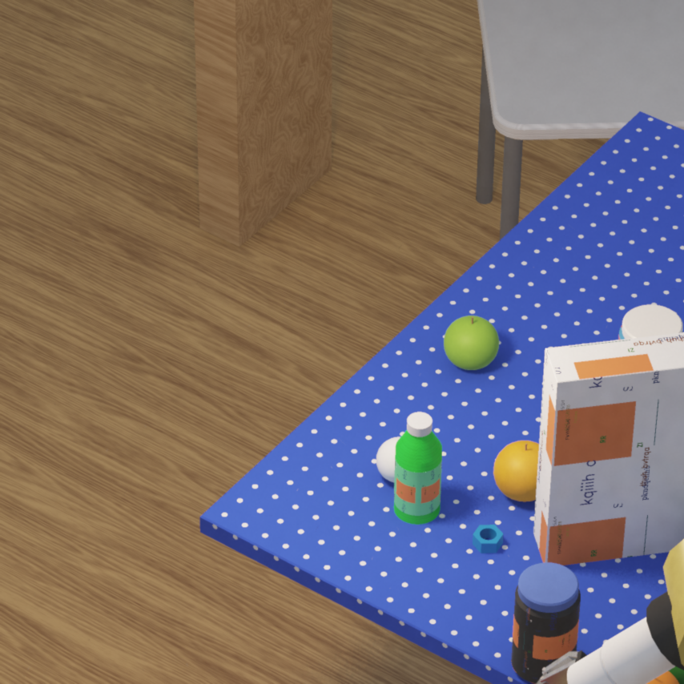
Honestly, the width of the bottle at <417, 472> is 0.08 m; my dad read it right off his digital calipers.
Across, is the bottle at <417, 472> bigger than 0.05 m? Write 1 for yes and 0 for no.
1

